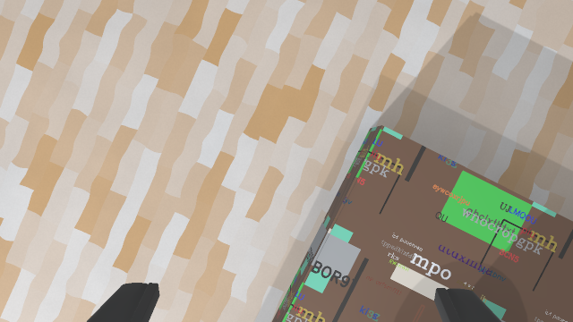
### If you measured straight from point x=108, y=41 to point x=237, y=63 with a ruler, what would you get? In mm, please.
63

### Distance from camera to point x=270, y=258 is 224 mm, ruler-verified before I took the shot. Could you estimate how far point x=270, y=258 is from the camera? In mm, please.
224

